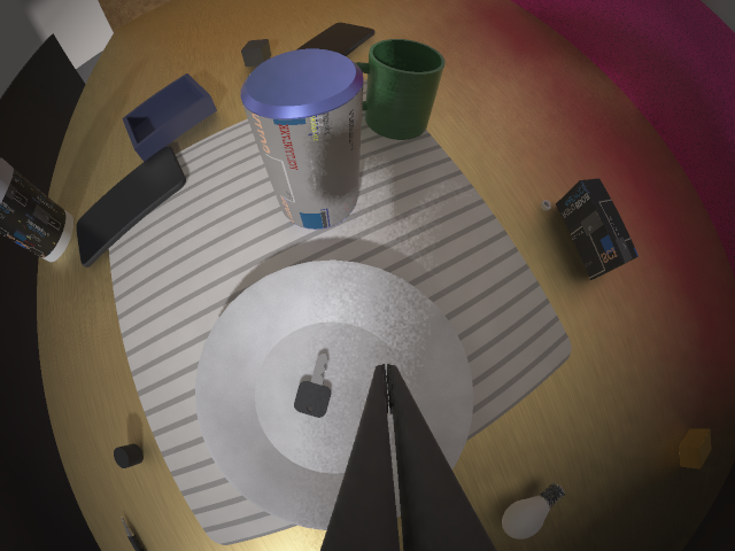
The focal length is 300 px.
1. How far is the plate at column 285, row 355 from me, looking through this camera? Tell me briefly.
Its depth is about 19.6 cm.
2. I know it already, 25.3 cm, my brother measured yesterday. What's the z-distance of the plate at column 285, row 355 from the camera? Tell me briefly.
Depth: 25.3 cm.
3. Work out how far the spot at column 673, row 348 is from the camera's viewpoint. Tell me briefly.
That's 27.5 cm.
